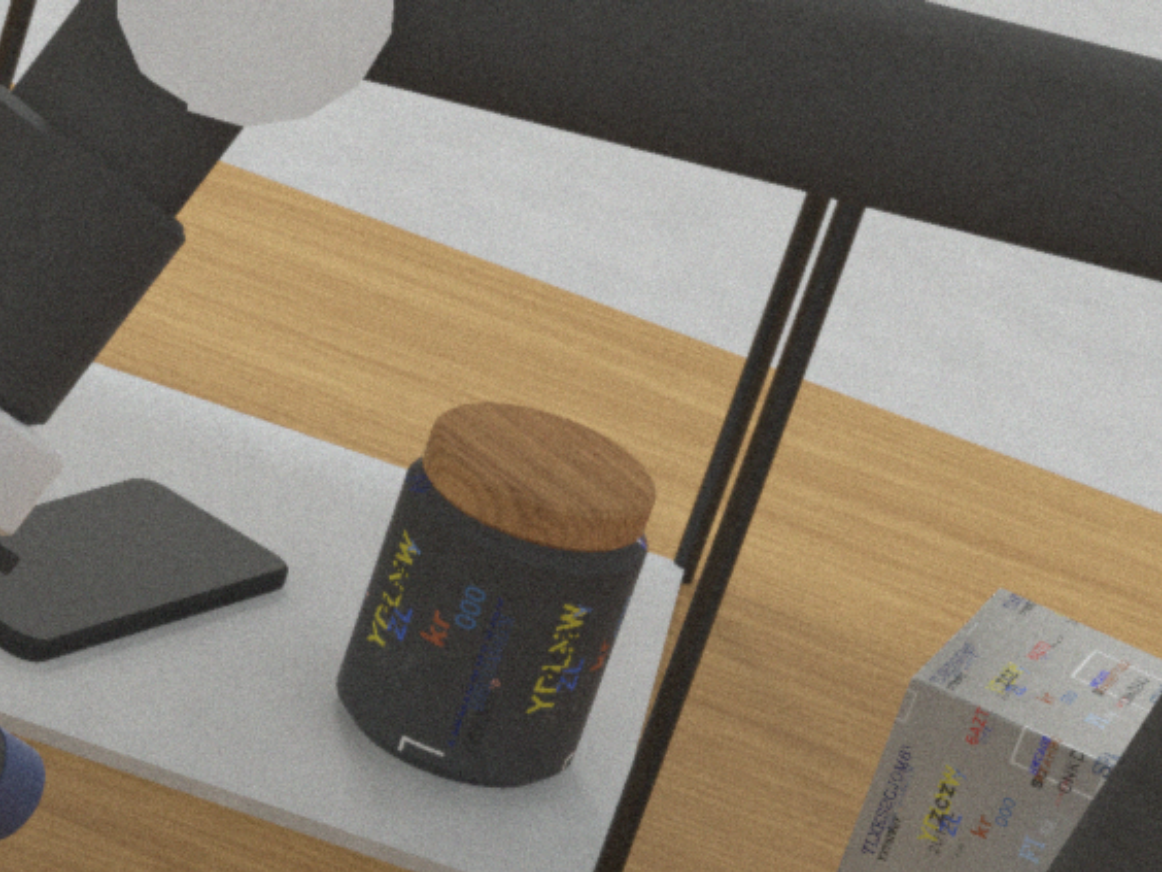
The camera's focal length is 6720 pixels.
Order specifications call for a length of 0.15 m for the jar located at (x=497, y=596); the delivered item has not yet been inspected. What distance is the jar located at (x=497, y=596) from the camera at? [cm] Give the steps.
True size ≈ 12.0 cm
Endpoints: (437, 776), (559, 416)
Apparent size = sqrt((559 - 437)^2 + (776 - 416)^2) = 380 px
Distance from the camera = focal length * true size / apparent size = 6720 * 12.0 / 380 = 212.2 cm
